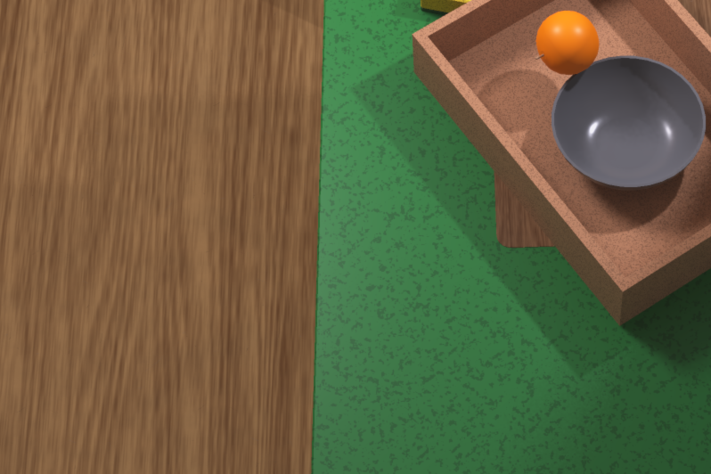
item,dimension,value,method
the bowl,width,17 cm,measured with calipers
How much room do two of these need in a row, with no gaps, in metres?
0.34 meters

